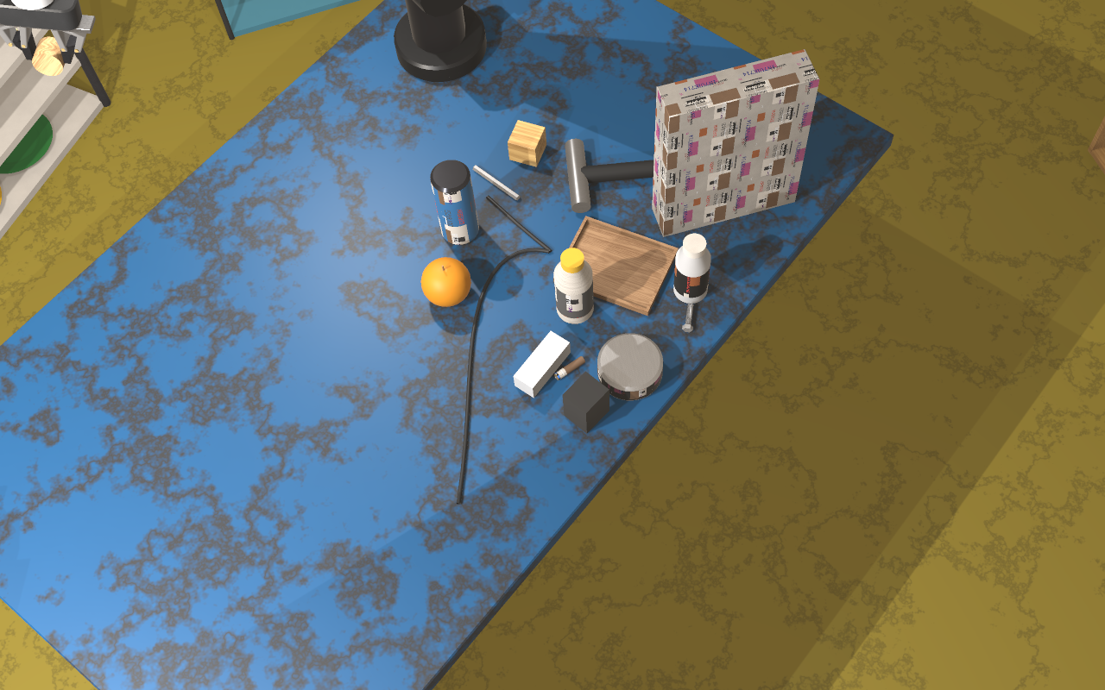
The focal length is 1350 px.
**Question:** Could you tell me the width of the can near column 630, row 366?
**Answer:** 0.08 meters

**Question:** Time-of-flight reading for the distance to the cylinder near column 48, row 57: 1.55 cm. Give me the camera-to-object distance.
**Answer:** Roughly 1.55 meters. The 1.55 cm figure must have the wrong number or unit.

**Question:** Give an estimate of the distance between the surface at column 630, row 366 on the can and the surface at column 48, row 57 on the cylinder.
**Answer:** 0.79 meters

